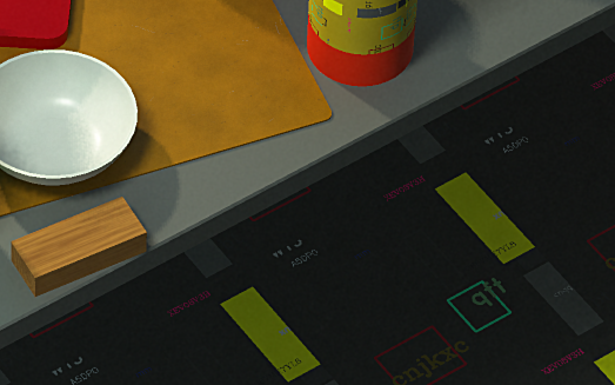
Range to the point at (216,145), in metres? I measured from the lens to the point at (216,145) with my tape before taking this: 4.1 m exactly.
4.1 m
